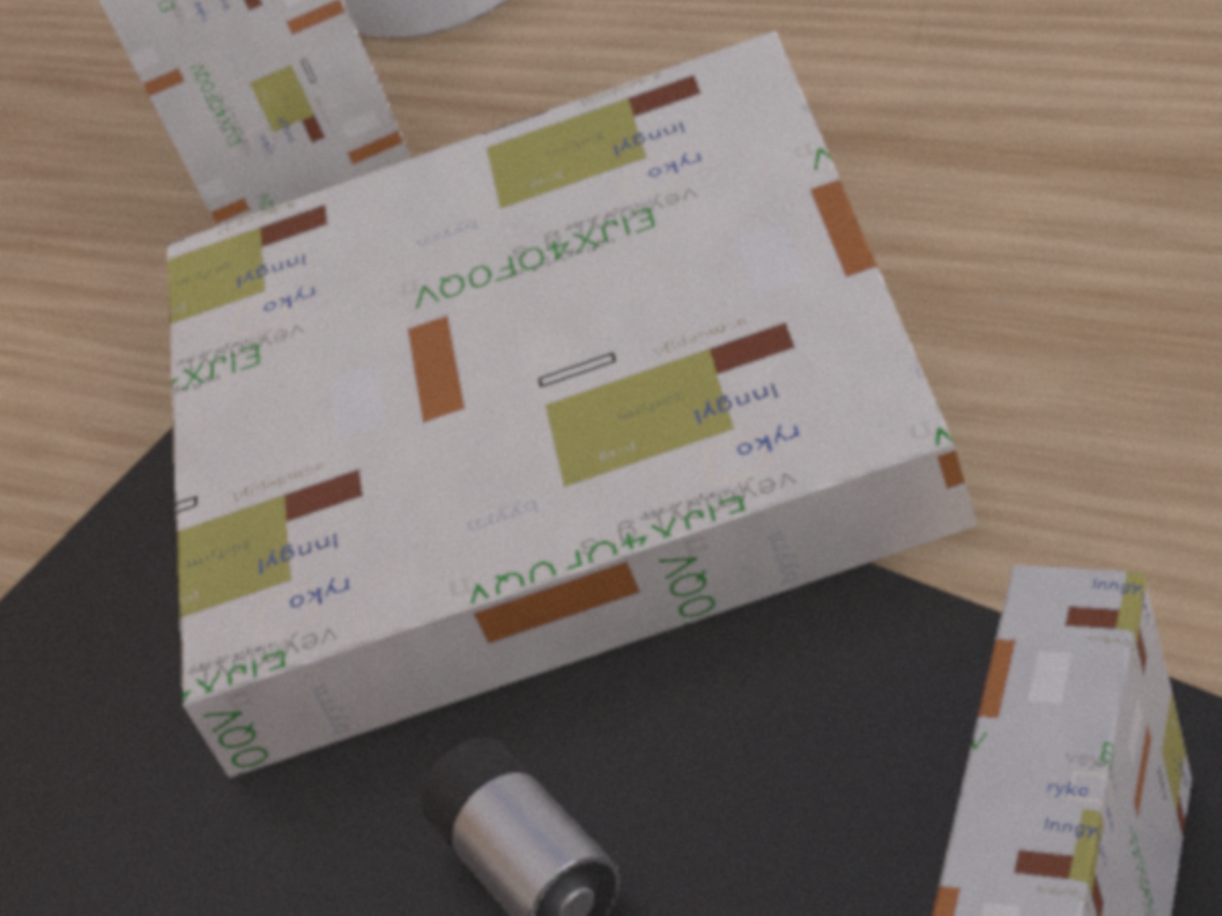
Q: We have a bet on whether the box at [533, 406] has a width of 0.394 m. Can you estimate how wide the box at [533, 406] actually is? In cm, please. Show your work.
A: Depth ≈ 65.8 cm
Edge pixels: (177, 516), (880, 276)
Span in the image = √((880 - 177)² + (516 - 276)²) = 743 px
Focal length ≈ 2350 px
True span = depth · span in the image / focal length = 65.8 · 743 / 2350 = 20.8 cm
